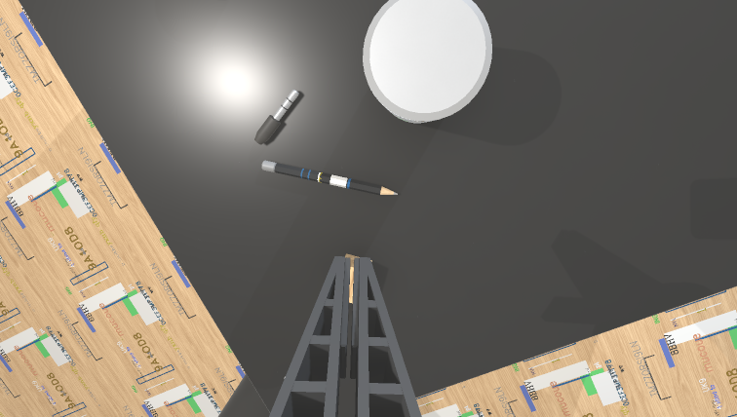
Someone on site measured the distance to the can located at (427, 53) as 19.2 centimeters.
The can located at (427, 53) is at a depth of 19.2 centimeters.
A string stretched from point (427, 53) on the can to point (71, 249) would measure 134.5 centimeters.
